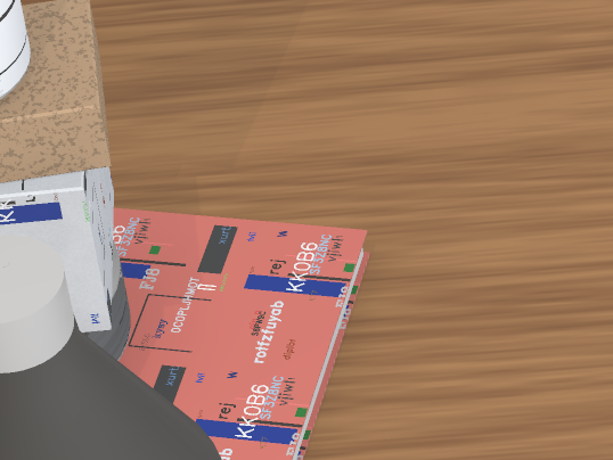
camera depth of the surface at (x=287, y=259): 1242 millimetres
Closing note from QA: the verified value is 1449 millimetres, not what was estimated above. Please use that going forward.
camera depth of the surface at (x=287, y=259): 1449 millimetres
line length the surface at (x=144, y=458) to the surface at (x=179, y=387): 431 millimetres
